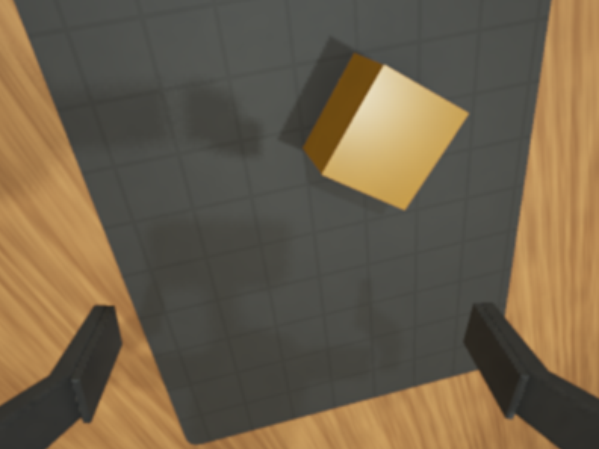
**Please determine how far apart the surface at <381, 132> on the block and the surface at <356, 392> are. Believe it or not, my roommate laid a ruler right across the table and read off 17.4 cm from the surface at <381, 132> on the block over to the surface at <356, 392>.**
17.4 cm.

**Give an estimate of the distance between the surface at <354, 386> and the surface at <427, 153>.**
15.9 cm.

